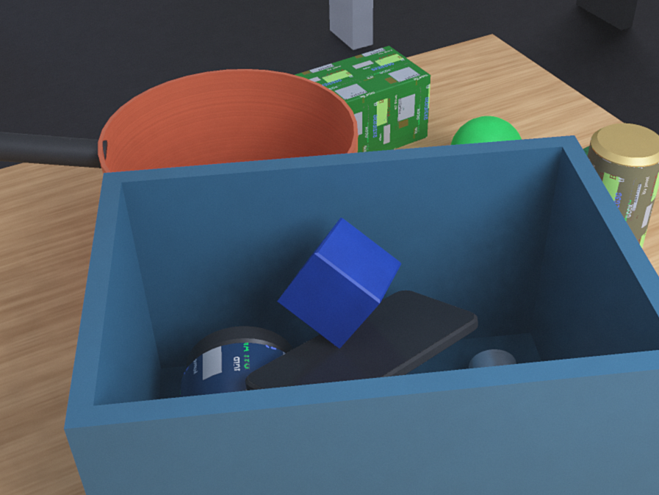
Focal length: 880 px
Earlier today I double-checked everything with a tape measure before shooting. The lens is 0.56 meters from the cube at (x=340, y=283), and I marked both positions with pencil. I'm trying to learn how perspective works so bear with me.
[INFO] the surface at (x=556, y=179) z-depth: 0.625 meters.
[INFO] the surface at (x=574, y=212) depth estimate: 0.595 meters.
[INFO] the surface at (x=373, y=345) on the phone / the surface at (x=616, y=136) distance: 0.266 meters.
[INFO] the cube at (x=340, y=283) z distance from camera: 0.56 meters.
